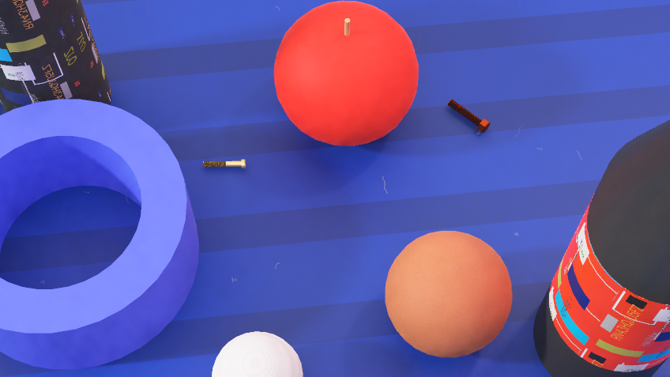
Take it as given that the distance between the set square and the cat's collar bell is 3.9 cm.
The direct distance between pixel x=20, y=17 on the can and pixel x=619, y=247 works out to 26.1 cm.
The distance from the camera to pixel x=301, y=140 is 53.3 cm.
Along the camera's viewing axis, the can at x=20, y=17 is 43.9 cm out.
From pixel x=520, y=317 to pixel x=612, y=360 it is 7 cm.
